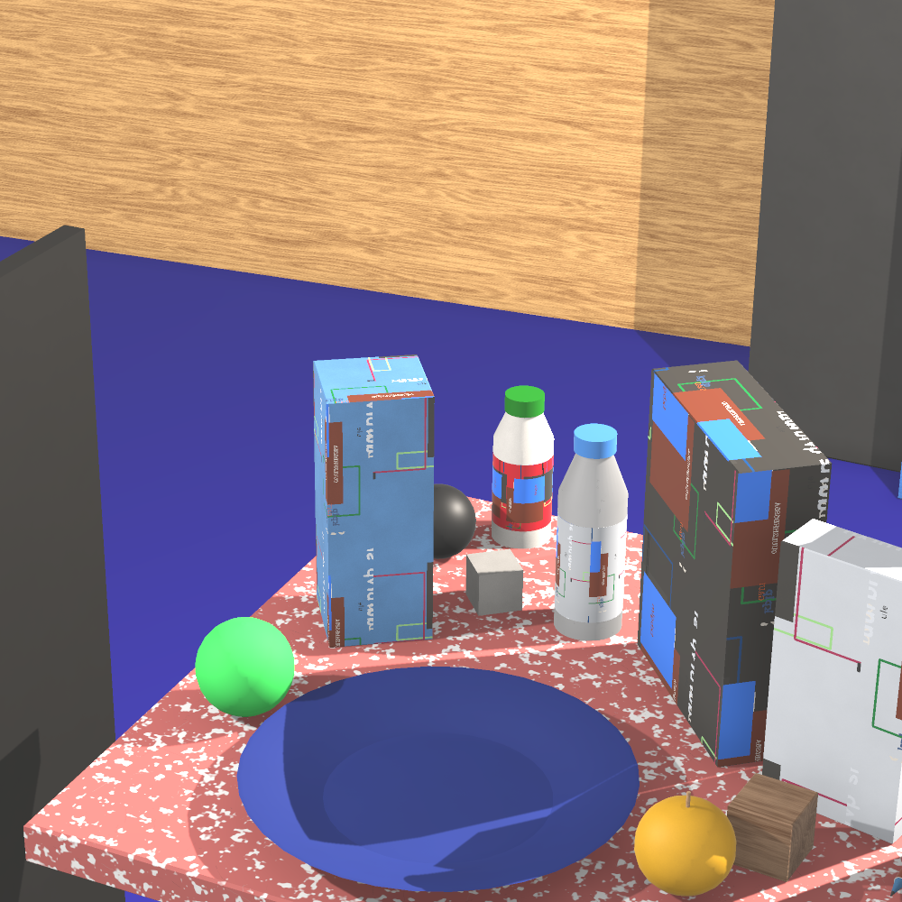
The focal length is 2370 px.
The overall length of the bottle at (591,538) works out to 16 cm.
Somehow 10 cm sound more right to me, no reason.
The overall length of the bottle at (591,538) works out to 16 cm.
